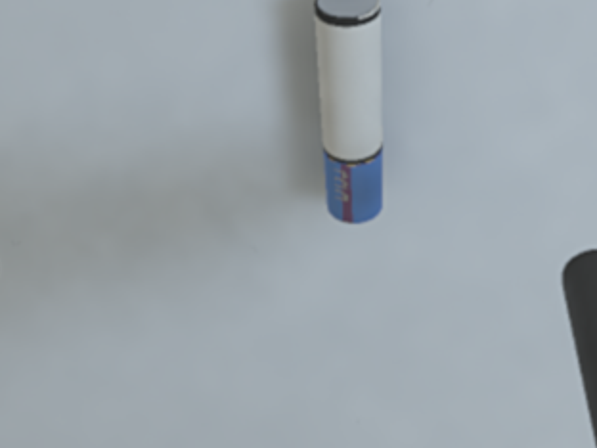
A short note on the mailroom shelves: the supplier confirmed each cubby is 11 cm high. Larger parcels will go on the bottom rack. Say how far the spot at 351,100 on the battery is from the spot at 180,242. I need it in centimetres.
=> 5.5 cm
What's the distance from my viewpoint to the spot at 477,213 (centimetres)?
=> 18.3 cm
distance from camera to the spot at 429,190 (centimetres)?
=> 17.9 cm
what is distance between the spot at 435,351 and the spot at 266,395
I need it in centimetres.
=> 4.1 cm
